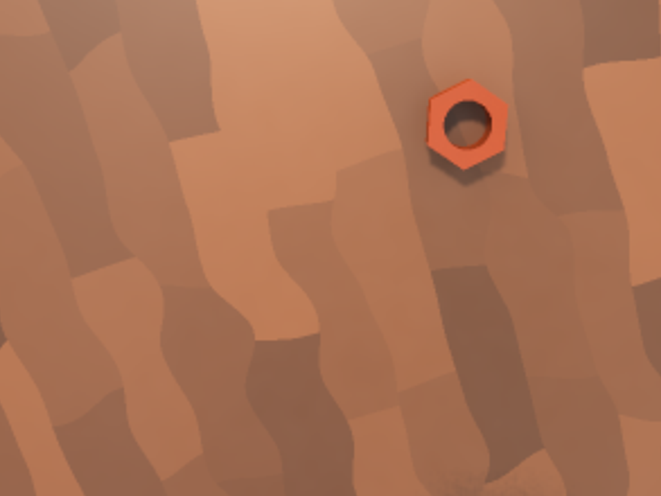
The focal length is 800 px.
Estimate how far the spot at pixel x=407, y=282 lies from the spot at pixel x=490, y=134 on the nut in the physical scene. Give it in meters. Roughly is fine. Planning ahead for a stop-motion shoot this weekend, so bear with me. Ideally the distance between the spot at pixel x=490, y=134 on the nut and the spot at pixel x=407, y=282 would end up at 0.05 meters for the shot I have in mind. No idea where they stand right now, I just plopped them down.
0.06
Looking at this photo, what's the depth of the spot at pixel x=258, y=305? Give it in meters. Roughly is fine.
0.3
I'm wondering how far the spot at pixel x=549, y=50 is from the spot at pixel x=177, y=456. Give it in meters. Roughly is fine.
0.2
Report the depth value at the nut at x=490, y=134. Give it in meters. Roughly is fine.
0.27
